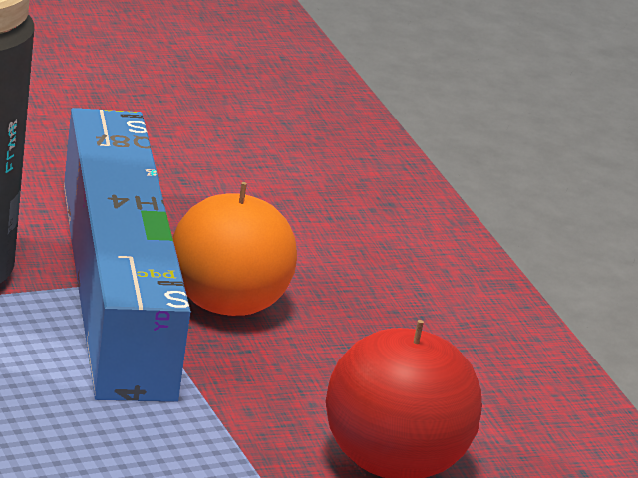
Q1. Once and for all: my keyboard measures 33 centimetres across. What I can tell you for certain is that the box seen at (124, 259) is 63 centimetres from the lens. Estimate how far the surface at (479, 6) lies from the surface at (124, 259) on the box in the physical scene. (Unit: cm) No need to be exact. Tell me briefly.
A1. I get 241 centimetres.

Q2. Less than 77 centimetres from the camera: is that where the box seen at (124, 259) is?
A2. yes

